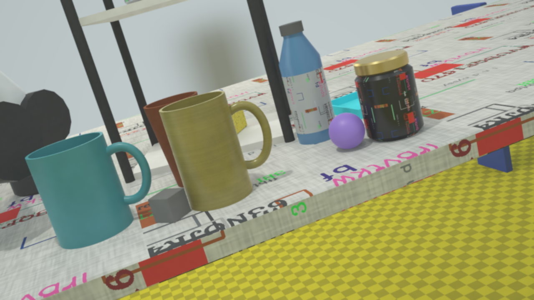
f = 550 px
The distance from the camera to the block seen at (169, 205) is 56.1 centimetres.
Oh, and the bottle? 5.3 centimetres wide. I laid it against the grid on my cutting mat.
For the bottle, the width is 5.3 centimetres.
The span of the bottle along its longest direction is 15.6 centimetres.
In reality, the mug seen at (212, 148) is 10.6 centimetres wide.
